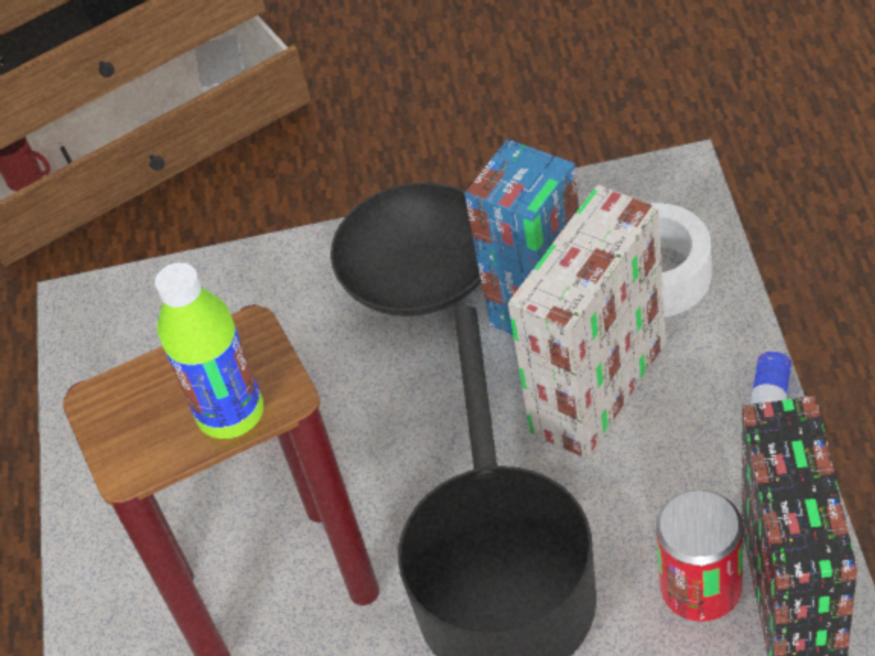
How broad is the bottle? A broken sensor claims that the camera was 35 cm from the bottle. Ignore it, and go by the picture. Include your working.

Distance ≈ 125.9 cm
Edges: (170, 363), (238, 337)
Apparent span = √((238 − 170)² + (363 − 337)²) = 73 px
Focal length ≈ 1700 px
True span = distance × apparent span ÷ focal length = 125.9 × 73 ÷ 1700 = 5.4 cm
